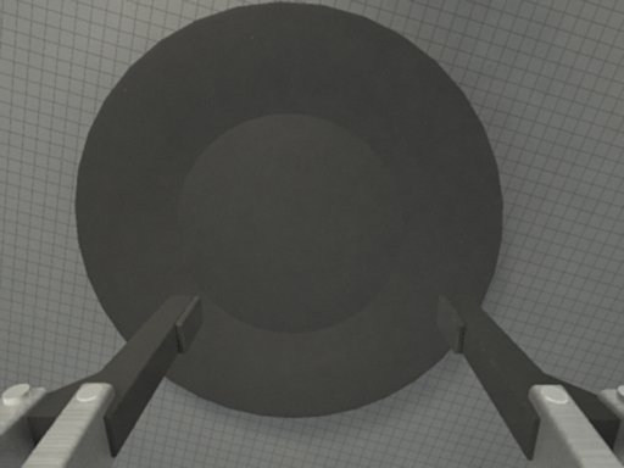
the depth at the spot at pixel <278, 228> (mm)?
242 millimeters
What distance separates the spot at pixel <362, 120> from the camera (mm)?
221 millimeters
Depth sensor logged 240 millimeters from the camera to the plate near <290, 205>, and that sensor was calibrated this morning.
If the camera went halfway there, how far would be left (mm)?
120 millimeters
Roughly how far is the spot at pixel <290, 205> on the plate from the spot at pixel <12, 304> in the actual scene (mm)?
210 millimeters
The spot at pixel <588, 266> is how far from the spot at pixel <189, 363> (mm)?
273 millimeters
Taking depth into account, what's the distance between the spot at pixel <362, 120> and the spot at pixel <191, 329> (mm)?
158 millimeters
